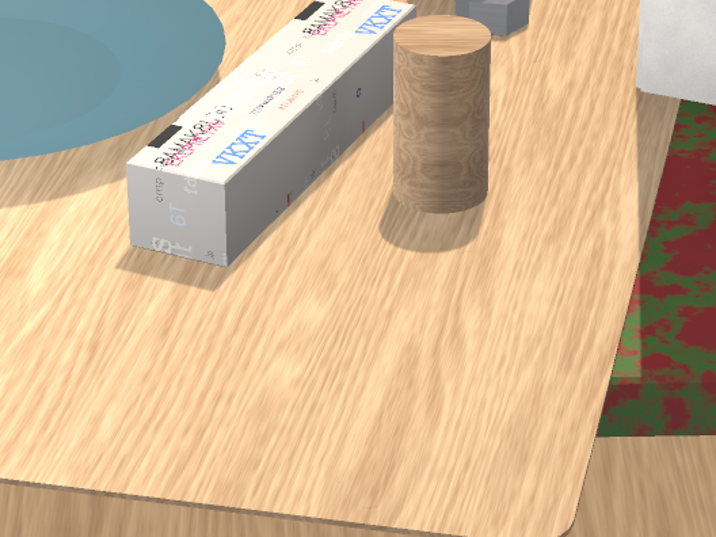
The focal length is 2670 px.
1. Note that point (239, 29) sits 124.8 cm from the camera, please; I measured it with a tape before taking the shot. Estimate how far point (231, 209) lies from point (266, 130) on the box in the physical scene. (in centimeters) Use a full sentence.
The segment joining point (266, 130) on the box and point (231, 209) has a length of 4.4 cm.
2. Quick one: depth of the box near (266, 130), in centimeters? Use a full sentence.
The box near (266, 130) has a depth from the camera of 107.2 cm.
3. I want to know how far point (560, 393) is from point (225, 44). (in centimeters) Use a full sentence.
Measured in 3D, the distance from point (560, 393) to point (225, 44) is 29.4 cm.
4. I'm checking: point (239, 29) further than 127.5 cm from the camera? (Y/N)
N
